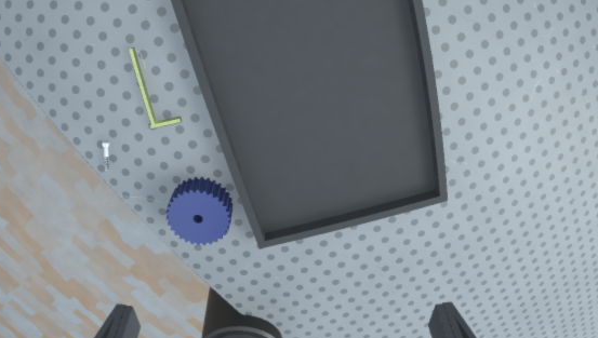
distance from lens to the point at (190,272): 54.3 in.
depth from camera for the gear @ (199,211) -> Approx. 12.5 in.
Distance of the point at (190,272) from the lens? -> 54.3 in.
